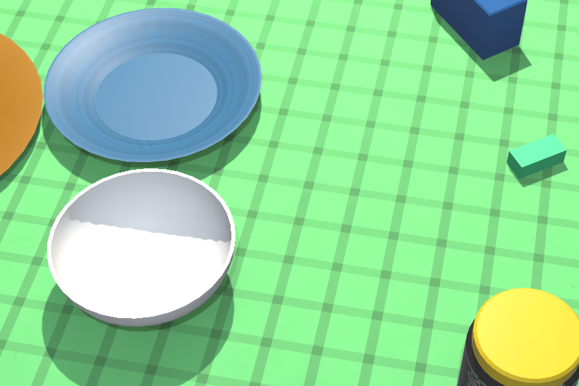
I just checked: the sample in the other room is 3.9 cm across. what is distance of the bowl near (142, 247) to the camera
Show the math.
Actual size ~ 14.1 cm
Opposite edges: (47, 247), (233, 247)
Apparent size = 233 - 47 = 186 px
Focal length ~ 1030 px
Depth = focal length * actual size / apparent size = 1030 * 14.1 / 186 = 78.1 cm
